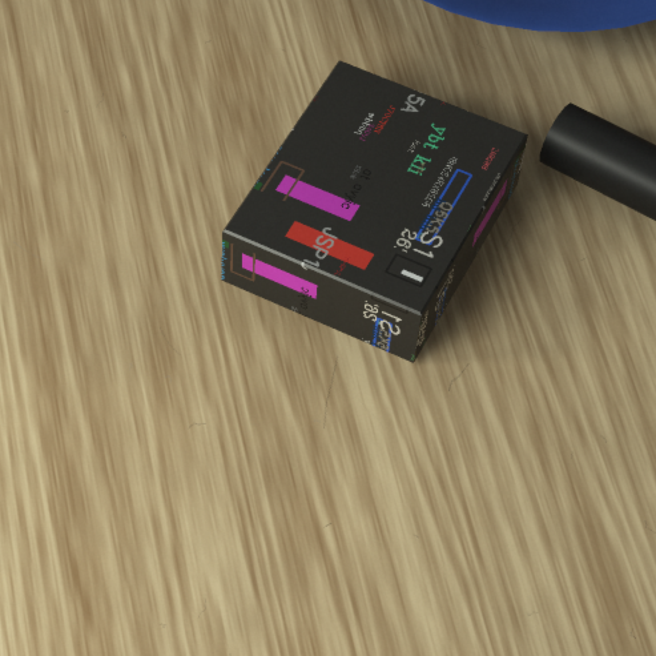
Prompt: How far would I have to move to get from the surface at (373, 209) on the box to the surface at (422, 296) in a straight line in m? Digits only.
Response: 0.041

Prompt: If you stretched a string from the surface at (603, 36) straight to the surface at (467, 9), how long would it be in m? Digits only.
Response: 0.062

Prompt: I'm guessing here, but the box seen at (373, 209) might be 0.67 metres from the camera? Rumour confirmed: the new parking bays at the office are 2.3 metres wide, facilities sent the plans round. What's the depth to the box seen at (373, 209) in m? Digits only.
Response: 0.695

